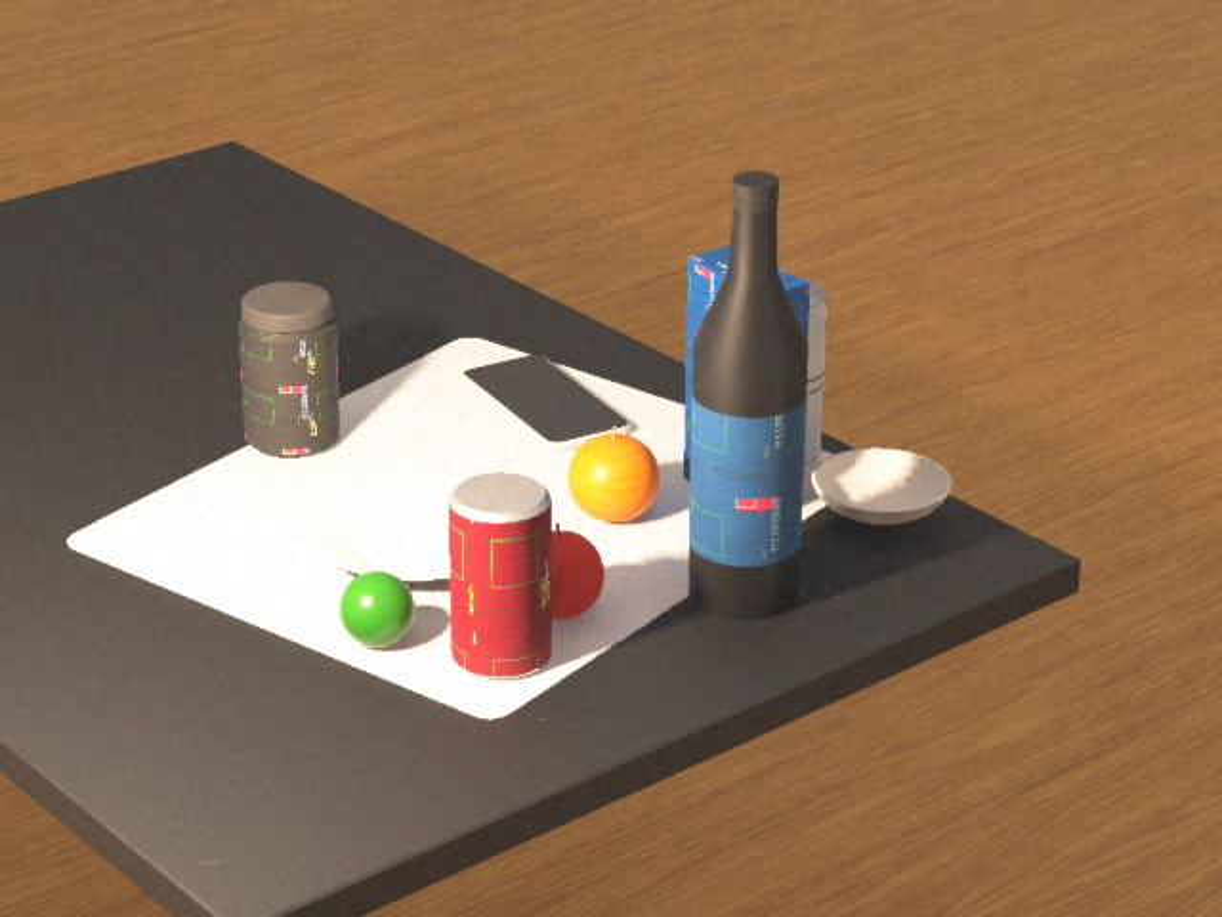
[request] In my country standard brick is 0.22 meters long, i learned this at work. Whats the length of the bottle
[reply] 0.31 meters
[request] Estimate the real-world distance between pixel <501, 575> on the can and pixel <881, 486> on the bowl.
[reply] 0.39 meters
